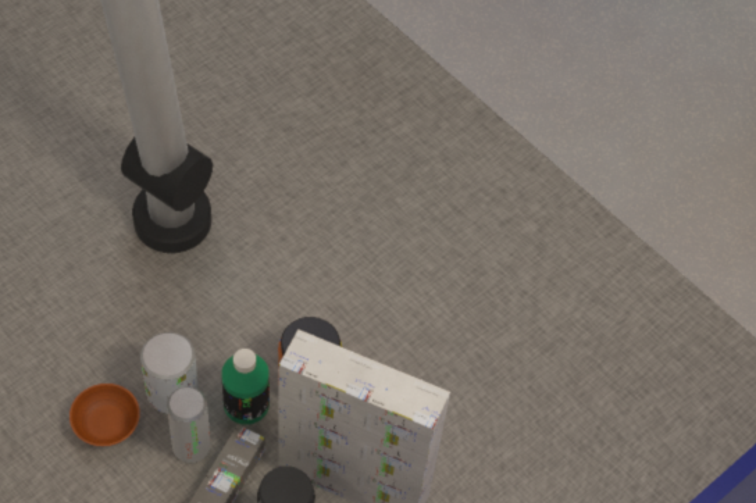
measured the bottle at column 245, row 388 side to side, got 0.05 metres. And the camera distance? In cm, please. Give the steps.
Actual size = 5.0 cm (your figure)
Opposite edges: (223, 386), (268, 386)
Size in pixels = 268 − 223 = 45 px
Focal length ≈ 1540 px
Depth = focal length × actual size / size in pixels = 1540 × 5.0 / 45 = 171.1 cm
